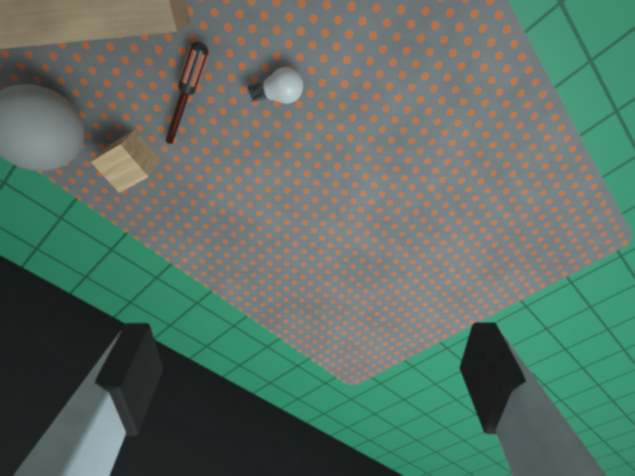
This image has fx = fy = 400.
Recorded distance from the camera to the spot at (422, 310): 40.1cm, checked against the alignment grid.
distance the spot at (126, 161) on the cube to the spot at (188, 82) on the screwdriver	6.9cm
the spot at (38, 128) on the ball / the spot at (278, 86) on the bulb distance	14.6cm
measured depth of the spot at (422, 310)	40.1cm
